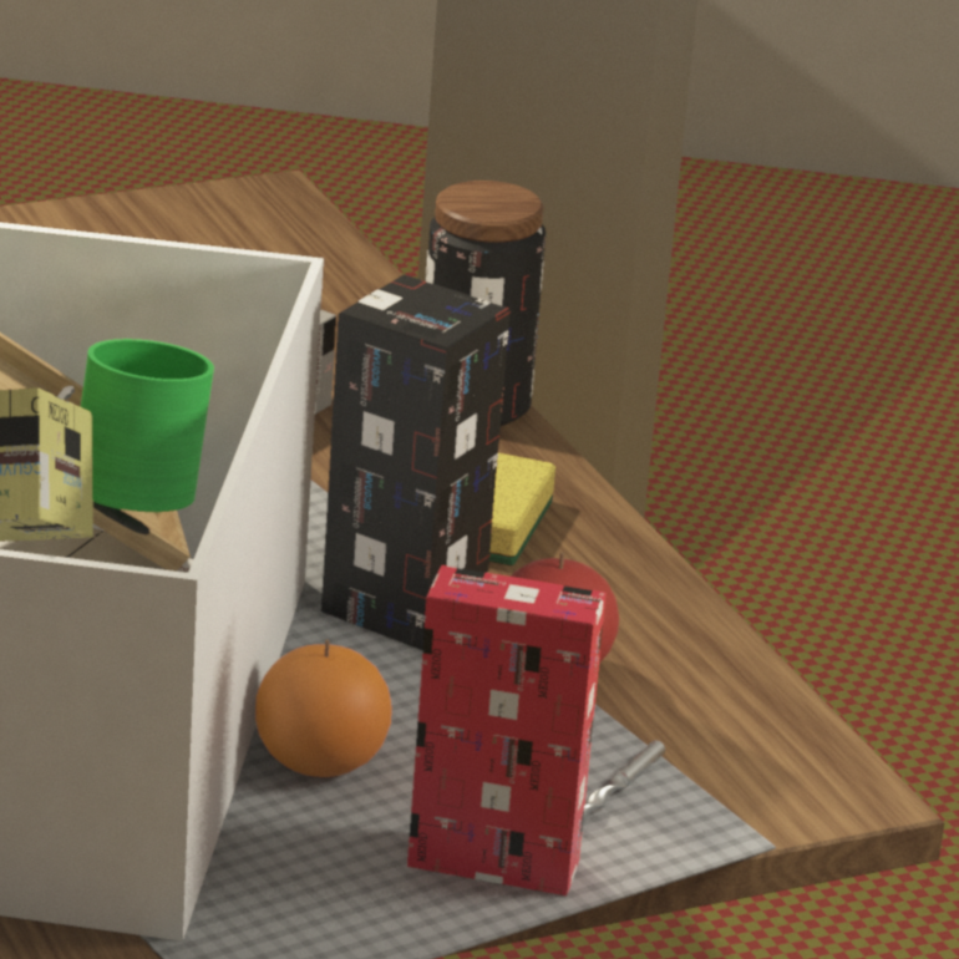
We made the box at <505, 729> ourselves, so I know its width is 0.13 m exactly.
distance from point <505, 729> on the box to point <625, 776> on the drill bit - 0.22 m
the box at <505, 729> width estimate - 0.13 m
